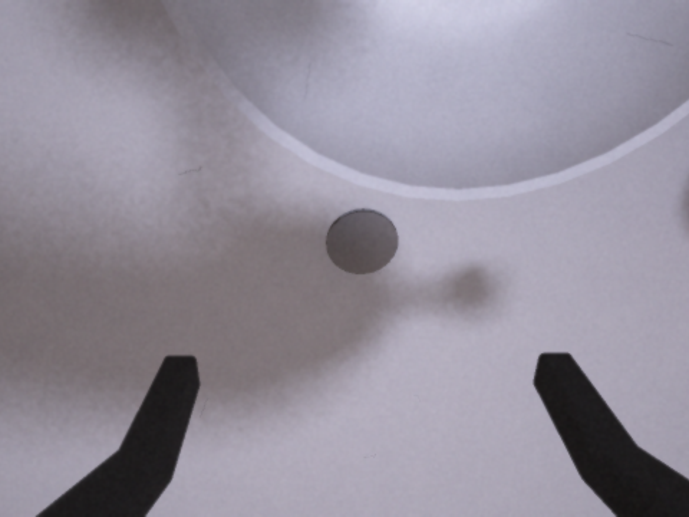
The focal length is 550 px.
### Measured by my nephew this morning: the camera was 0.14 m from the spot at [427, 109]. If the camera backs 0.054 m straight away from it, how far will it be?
0.194 m.

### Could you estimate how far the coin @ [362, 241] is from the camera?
0.171 m.

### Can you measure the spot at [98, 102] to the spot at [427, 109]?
0.088 m.

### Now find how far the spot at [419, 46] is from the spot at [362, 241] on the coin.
0.059 m.

